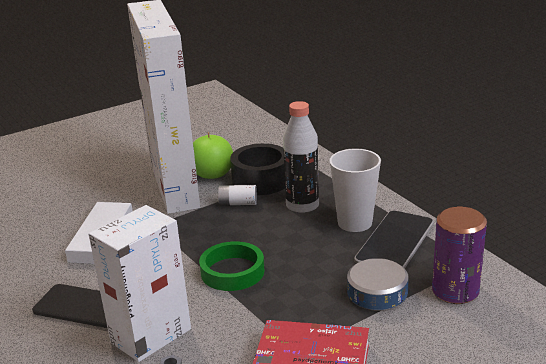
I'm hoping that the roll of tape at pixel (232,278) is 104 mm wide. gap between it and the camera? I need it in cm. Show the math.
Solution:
Actual size: about 9.3 cm
Endpoints: (199, 266), (263, 266)
Apparent size = 263 - 199 = 64 px
Focal length: about 830 px
Distance from the camera = focal length * actual size / apparent size = 830 * 9.3 / 64 = 120.6 cm
